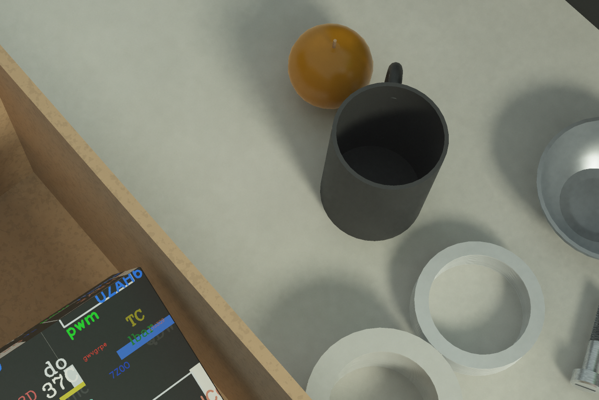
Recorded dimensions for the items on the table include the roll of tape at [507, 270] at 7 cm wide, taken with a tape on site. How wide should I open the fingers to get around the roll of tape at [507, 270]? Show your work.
Physical size ≈ 7.0 cm (as stated)
Answer: 7.0 cm
